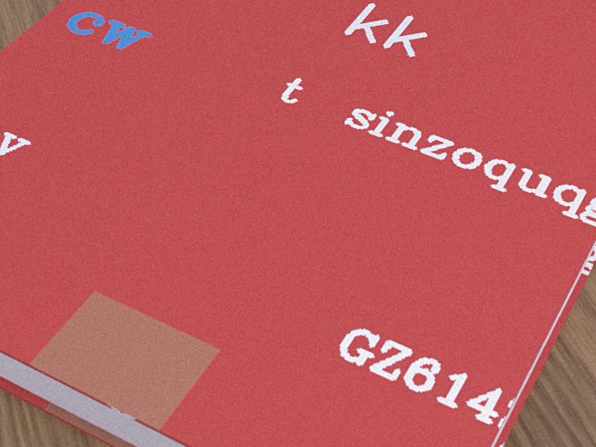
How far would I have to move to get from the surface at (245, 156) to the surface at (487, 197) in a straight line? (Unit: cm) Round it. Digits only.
5

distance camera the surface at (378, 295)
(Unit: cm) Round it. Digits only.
21

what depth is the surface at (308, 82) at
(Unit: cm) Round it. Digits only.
26

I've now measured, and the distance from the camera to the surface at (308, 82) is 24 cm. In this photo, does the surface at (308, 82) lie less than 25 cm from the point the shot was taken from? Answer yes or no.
Yes.

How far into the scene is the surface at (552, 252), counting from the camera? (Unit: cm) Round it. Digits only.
20

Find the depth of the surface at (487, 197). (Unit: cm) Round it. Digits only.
21

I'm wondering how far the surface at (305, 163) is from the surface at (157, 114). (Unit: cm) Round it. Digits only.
4

